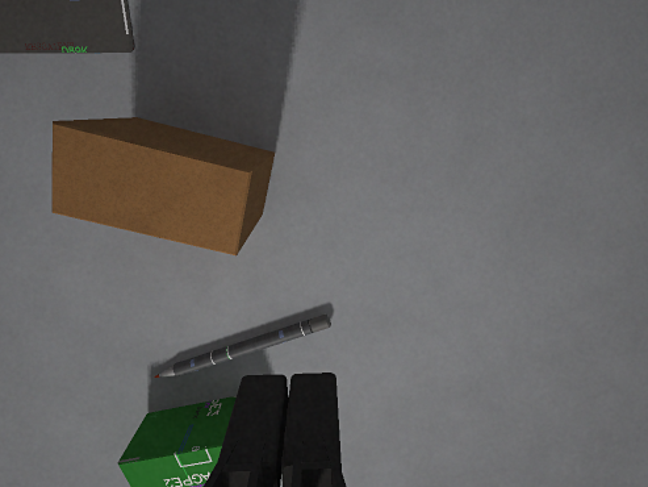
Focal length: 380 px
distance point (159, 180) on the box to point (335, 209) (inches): 3.8
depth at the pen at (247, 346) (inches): 9
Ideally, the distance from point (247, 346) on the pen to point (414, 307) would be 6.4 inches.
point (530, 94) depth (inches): 7.4
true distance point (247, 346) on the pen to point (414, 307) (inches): 4
